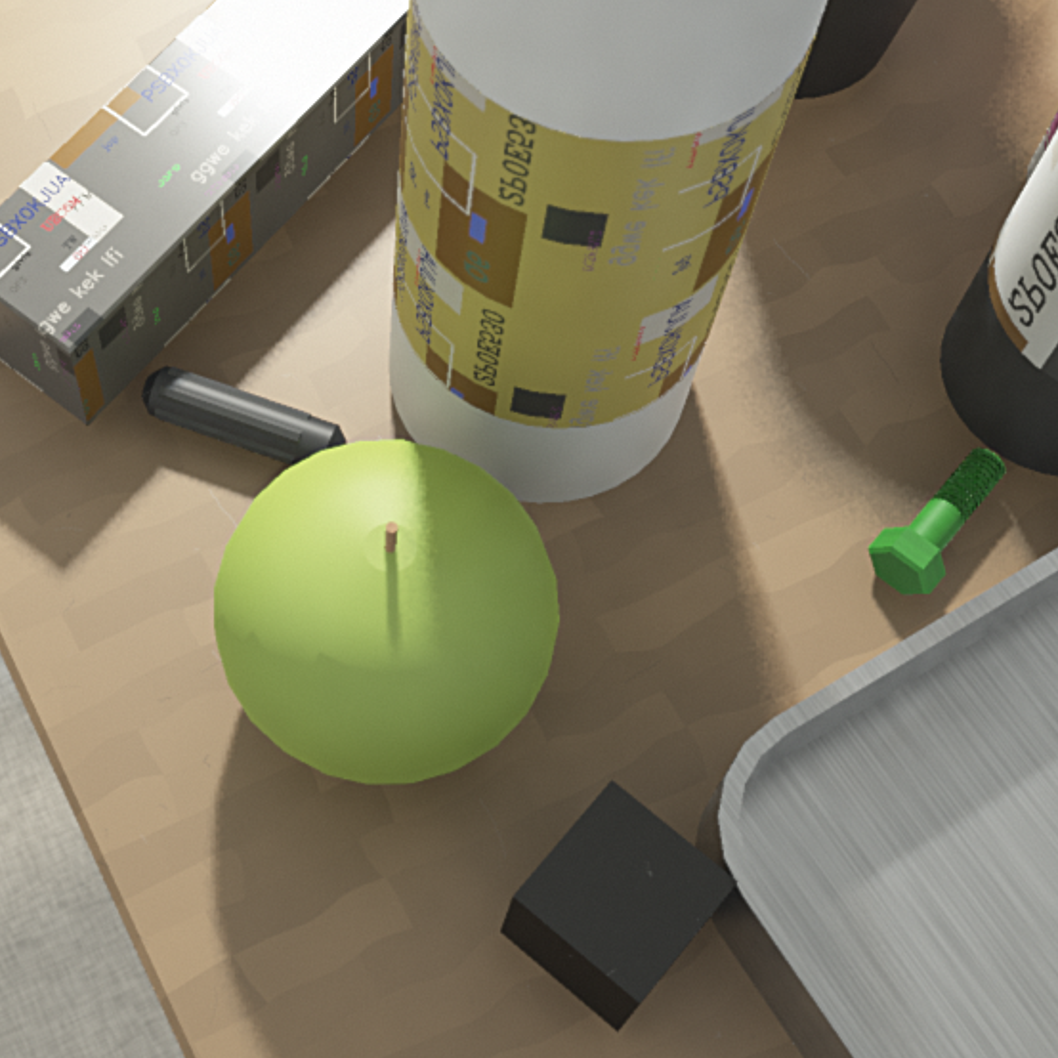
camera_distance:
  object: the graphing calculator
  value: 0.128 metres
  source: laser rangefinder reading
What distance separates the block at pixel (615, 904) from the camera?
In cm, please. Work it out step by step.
True span ≈ 3.3 cm
Endpoints: (550, 853), (677, 956)
Span in the image = √((677 − 550)² + (956 − 853)²) = 164 px
Focal length ≈ 1930 px
Distance = focal length × true span ÷ span in the image = 1930 × 3.3 ÷ 164 = 38.8 cm
